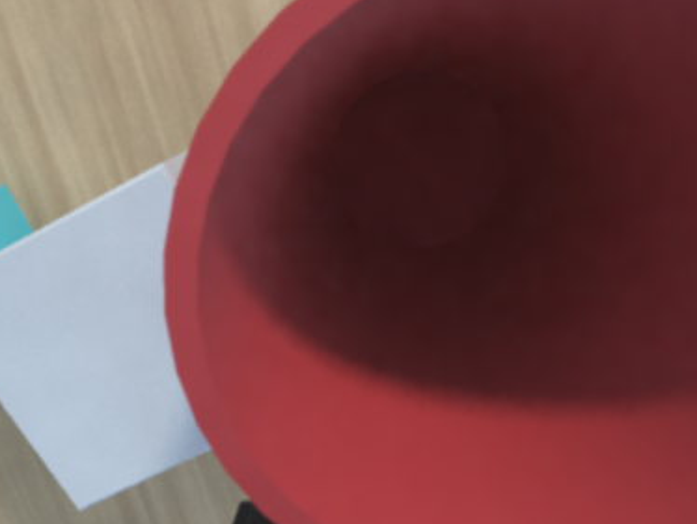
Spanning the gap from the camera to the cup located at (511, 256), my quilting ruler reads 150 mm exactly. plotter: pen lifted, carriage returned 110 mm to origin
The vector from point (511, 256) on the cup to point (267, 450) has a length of 89 mm.
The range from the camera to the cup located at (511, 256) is 150 mm.
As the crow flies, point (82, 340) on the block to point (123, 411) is 16 mm.
